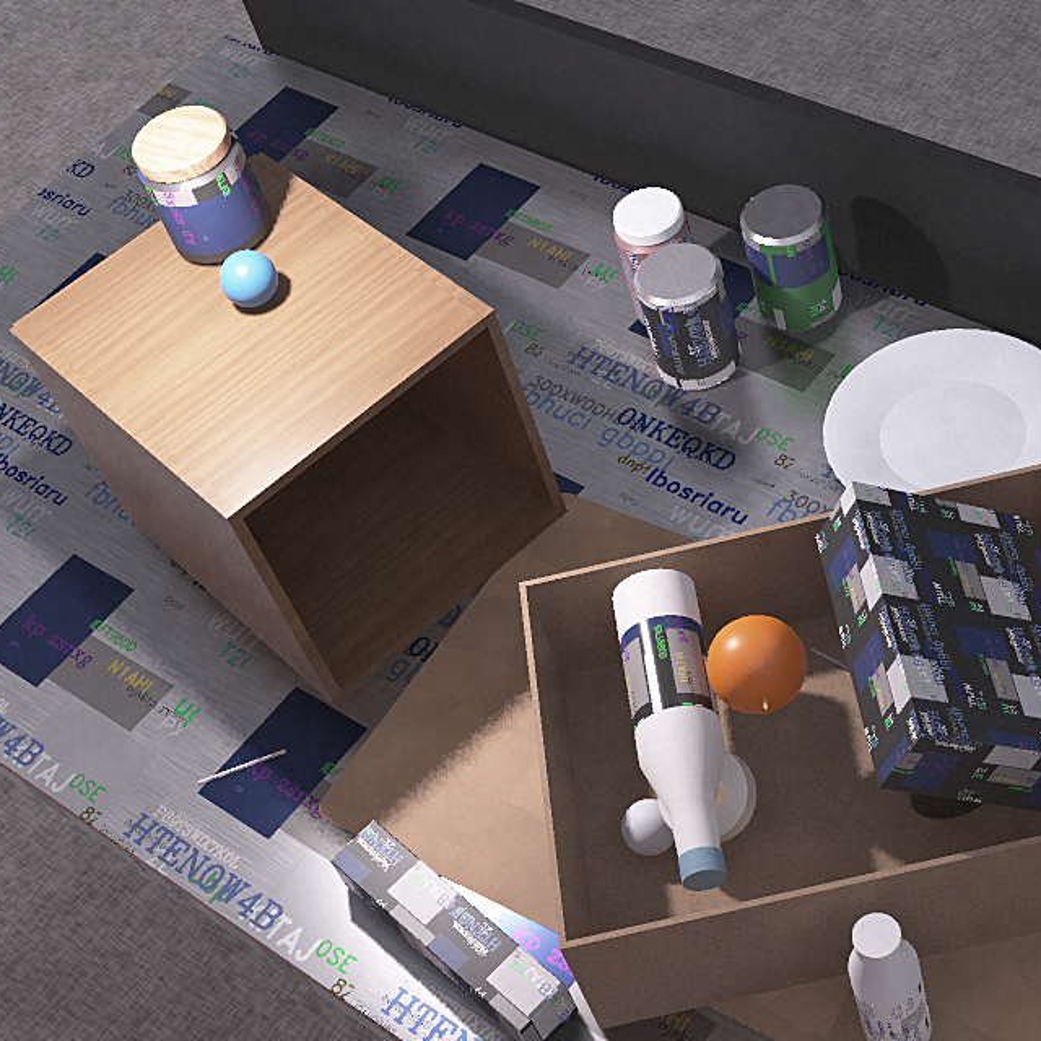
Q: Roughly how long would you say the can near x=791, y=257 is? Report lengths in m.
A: Approximately 0.12 meters
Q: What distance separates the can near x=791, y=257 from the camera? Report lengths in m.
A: Approximately 1.65 meters
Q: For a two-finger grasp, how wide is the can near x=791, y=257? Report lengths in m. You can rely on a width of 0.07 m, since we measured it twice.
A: 0.07 meters
